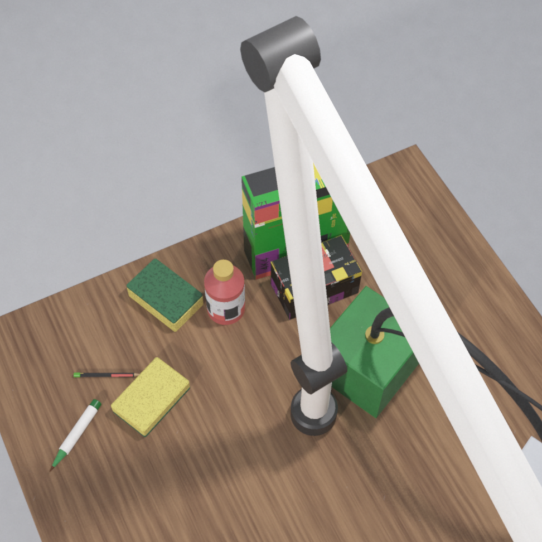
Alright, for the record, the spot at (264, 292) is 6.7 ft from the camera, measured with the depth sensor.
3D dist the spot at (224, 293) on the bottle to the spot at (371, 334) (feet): 1
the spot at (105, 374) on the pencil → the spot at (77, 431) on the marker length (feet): 0.4
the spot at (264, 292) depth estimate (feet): 6.7
